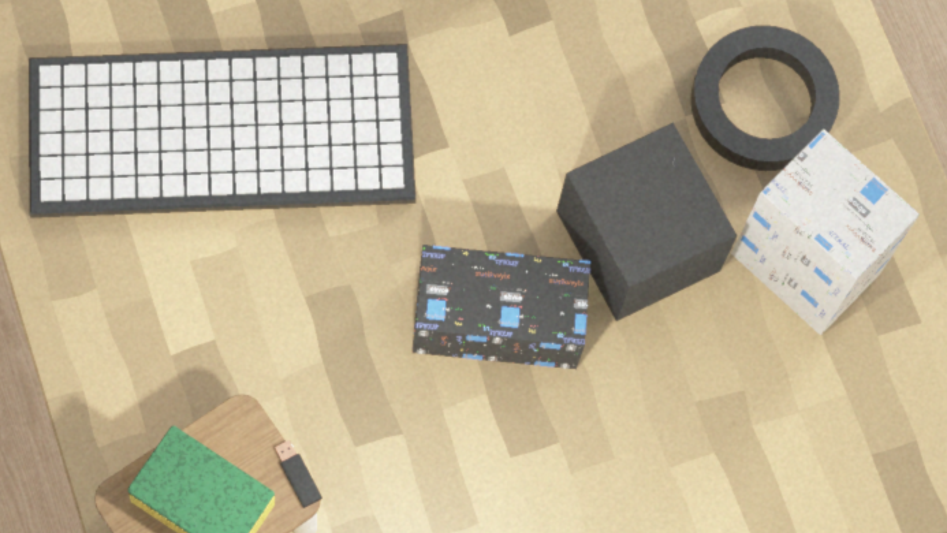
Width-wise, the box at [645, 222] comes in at 0.11 m.
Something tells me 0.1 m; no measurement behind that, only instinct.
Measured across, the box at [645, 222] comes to 0.11 m.
